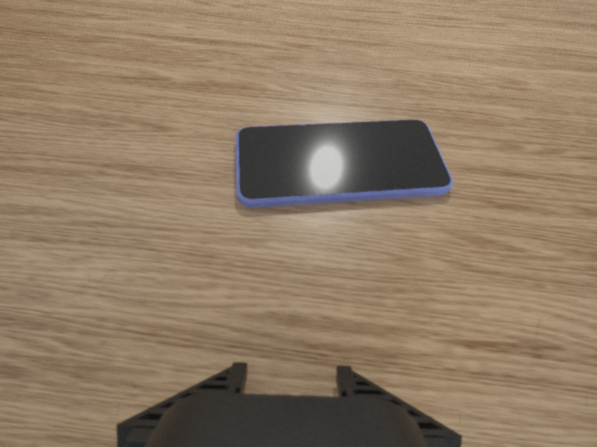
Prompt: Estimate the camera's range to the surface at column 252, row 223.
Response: 0.217 meters

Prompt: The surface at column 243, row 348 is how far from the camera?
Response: 0.176 meters

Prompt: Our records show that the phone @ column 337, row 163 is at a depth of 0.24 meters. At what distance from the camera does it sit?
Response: 0.24 meters

